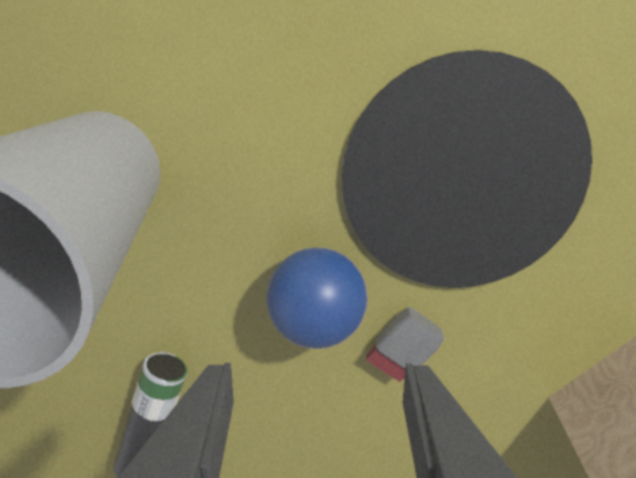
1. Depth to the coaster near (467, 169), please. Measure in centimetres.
24.2 centimetres
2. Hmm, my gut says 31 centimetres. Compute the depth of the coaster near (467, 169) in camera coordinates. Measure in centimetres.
24.2 centimetres
